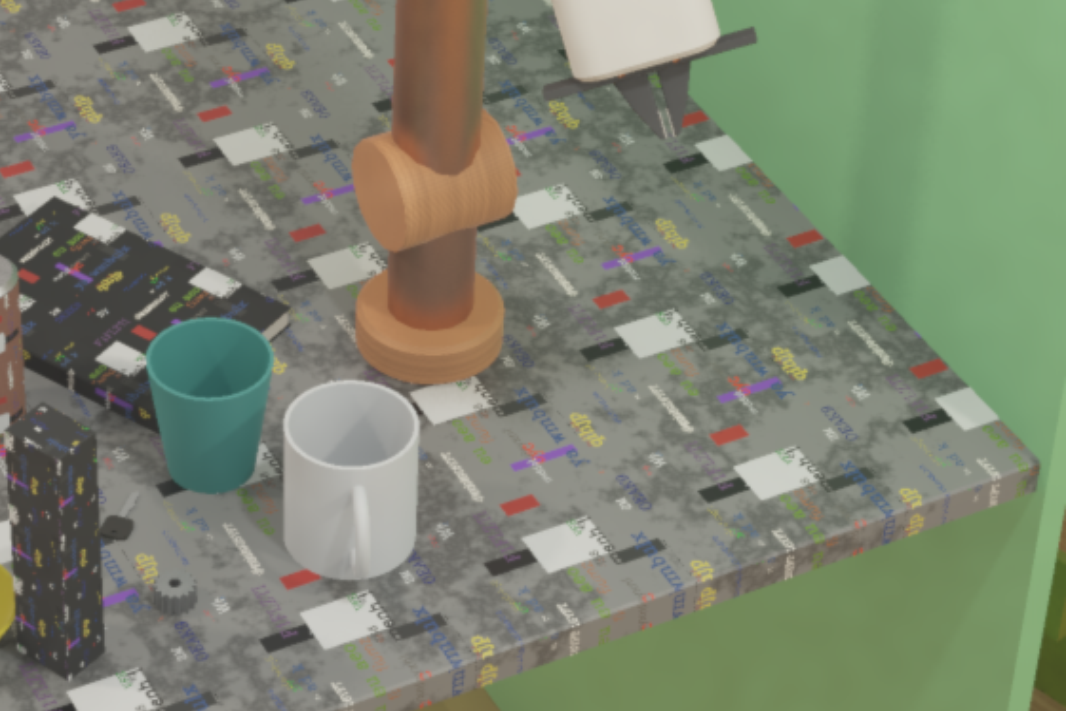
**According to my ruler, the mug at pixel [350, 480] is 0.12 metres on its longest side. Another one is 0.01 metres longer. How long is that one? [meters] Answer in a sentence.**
Going by the figure you gave, it's 0.13 metres.

